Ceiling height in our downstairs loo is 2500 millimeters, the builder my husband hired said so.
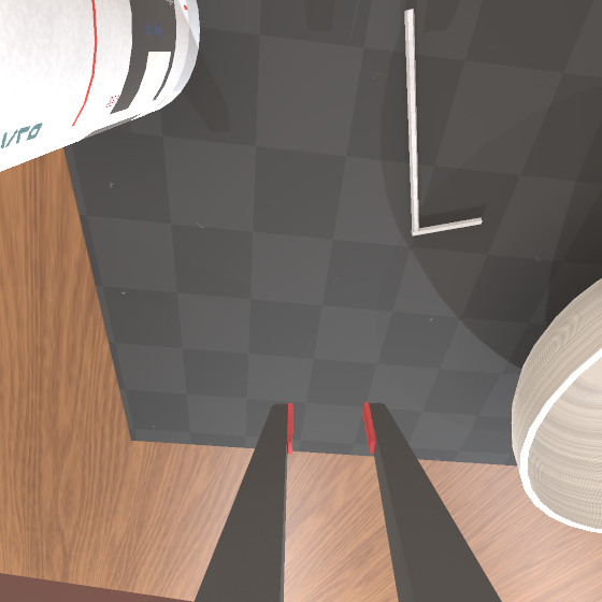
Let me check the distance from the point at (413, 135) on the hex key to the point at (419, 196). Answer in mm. ~26 millimeters
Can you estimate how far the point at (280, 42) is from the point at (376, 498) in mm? ~298 millimeters
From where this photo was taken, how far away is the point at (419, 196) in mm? ~160 millimeters
